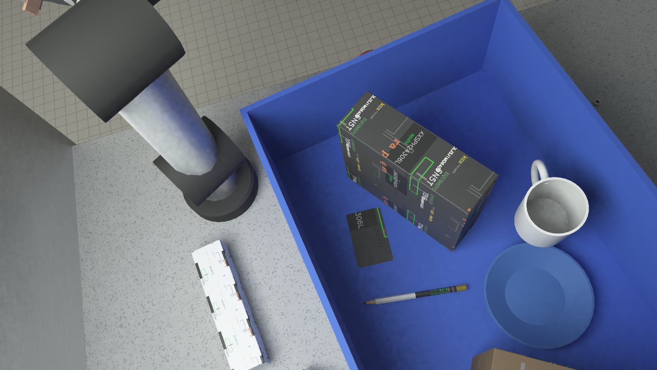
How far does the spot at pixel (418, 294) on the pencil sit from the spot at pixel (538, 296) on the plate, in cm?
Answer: 16.5 cm
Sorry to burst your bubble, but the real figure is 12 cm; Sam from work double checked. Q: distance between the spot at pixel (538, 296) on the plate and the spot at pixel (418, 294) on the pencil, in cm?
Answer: 12 cm
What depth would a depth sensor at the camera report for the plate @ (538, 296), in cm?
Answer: 50.5 cm
